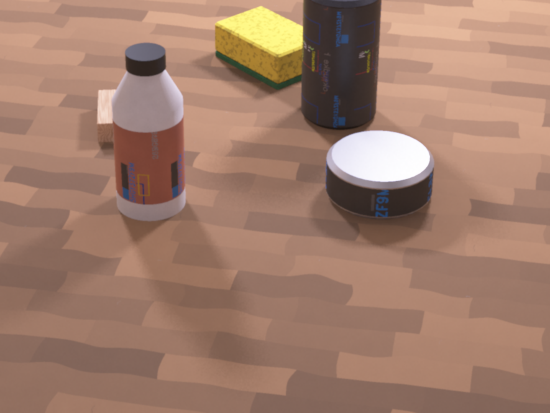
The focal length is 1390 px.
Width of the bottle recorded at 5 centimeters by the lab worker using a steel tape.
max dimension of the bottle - 13 centimeters
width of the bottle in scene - 5 centimeters
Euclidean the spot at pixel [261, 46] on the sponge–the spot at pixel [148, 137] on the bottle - 23 centimeters
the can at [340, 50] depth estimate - 109 centimeters
